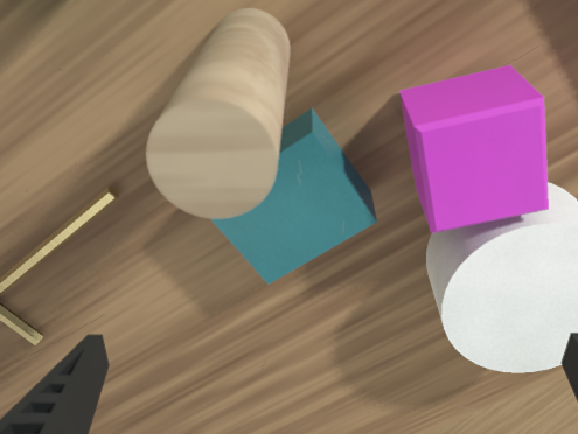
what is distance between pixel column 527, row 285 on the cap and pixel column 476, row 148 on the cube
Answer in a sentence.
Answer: The straight-line distance between pixel column 527, row 285 on the cap and pixel column 476, row 148 on the cube is 0.048 metres.
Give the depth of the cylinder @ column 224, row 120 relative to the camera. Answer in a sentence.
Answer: In camera coordinates, the cylinder @ column 224, row 120 has a depth of 0.098 metres.
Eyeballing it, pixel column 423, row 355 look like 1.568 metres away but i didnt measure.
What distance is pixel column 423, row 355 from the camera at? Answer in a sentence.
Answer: Relative to the camera, pixel column 423, row 355 sits at a depth of 0.219 metres.
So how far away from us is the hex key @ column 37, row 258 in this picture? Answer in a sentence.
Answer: Relative to the camera, the hex key @ column 37, row 258 sits at a depth of 0.198 metres.
